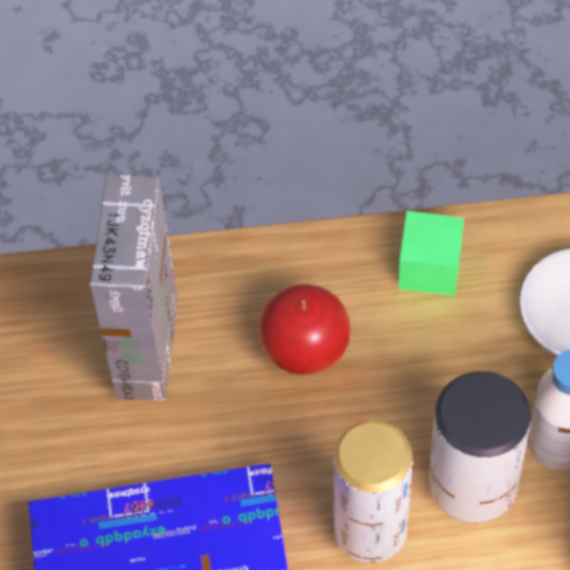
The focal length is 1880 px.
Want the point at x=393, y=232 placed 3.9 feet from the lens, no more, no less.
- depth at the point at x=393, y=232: 4.9 feet.
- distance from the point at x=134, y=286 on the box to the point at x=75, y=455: 0.6 feet.
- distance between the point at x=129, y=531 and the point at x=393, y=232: 1.1 feet.
